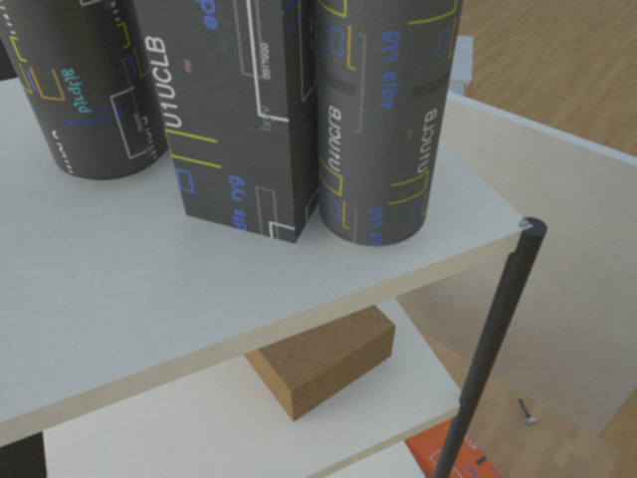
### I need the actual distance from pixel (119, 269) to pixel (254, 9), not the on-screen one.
~13.3 centimeters.

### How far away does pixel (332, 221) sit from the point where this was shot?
~25.6 centimeters.

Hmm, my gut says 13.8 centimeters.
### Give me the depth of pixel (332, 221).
~25.6 centimeters.

